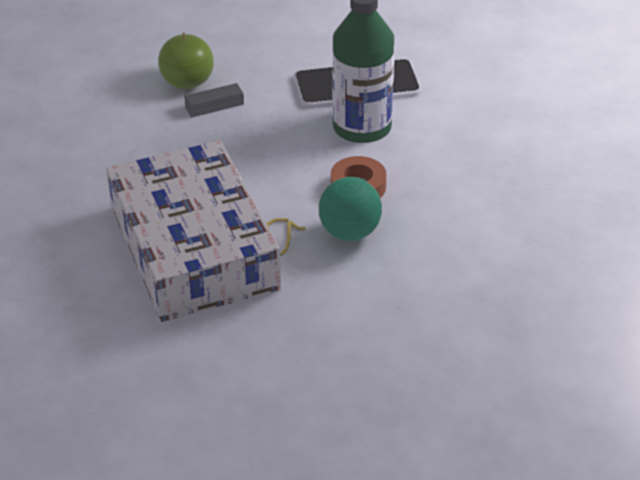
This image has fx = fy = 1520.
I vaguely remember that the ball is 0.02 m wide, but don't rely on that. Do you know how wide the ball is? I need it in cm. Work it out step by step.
Depth ~ 156.5 cm
Opposite edges: (318, 209), (381, 209)
Size in pixels = 381 - 318 = 63 px
Actual size = depth * size in pixels / focal length = 156.5 * 63 / 1520 = 6.5 cm
